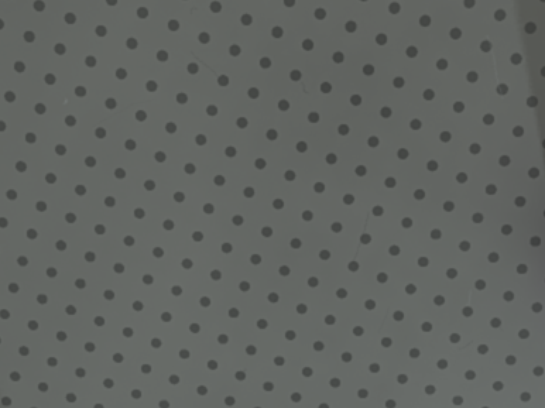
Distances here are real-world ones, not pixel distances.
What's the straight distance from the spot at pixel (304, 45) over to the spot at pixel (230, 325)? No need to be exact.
12cm

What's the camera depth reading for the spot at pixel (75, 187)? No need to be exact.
36cm

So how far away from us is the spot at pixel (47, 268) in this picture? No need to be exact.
37cm

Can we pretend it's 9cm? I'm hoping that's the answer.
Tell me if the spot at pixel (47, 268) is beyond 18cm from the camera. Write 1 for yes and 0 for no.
1

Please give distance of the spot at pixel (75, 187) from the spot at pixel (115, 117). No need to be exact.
3cm

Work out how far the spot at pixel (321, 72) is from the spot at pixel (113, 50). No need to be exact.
8cm

